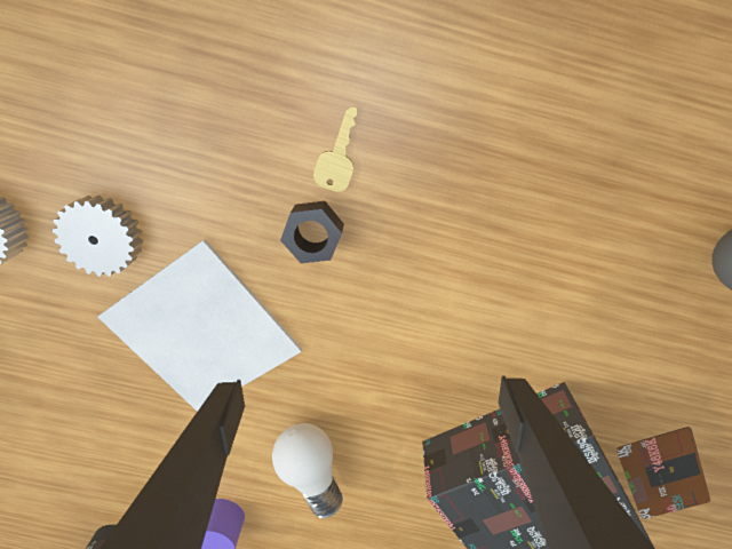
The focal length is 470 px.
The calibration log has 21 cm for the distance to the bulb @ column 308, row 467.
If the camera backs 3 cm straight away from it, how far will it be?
24 cm.
